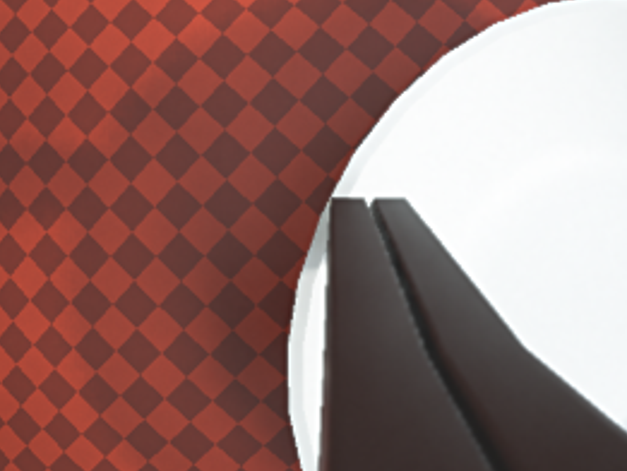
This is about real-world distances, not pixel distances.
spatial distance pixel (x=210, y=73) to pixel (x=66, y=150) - 4.7 cm.
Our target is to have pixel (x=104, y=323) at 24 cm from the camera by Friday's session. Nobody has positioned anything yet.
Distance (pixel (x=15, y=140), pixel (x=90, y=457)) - 9.6 cm.
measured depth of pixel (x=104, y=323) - 15.1 cm.
